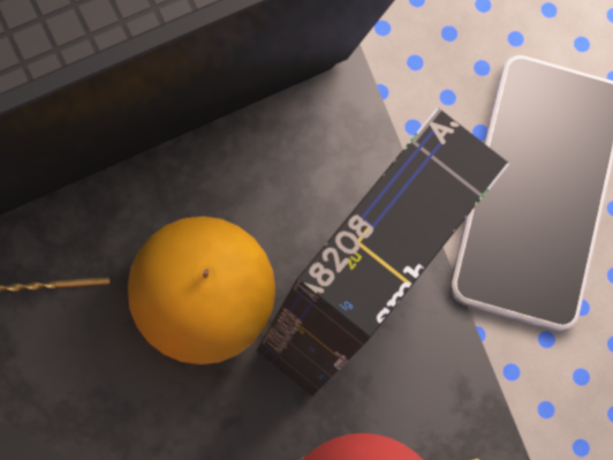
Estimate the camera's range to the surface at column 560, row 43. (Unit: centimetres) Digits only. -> 81.5
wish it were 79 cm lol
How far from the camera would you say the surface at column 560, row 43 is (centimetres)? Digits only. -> 81.5
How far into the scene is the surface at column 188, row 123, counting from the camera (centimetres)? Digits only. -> 74.8
